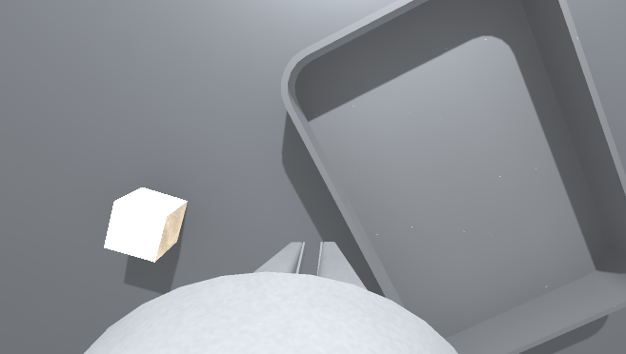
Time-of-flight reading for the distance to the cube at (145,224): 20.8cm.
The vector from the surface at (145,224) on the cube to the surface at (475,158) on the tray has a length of 19.4cm.
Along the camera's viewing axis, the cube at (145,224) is 20.8cm out.
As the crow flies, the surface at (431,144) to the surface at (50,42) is 22.6cm.
